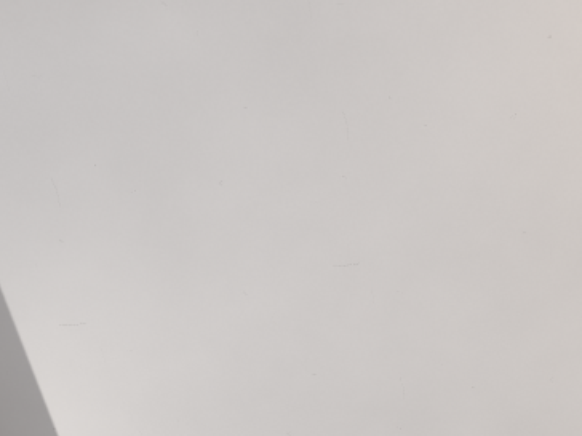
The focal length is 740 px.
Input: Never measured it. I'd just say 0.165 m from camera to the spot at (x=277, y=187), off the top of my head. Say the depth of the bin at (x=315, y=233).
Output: 0.205 m
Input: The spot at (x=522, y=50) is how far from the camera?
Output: 0.19 m
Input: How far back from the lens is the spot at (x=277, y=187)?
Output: 0.201 m
